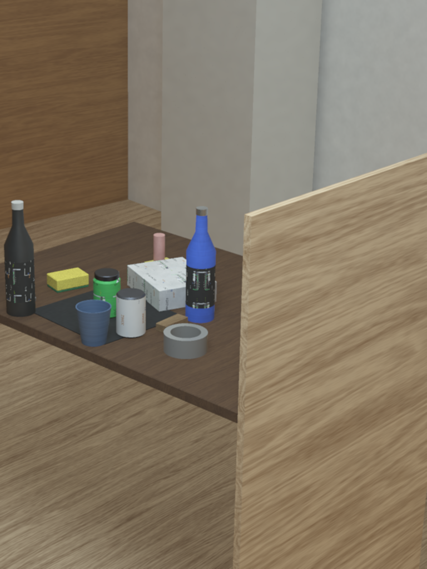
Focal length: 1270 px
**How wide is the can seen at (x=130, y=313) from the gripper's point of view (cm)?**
7 centimeters.

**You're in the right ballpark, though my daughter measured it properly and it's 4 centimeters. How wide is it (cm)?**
4 centimeters.

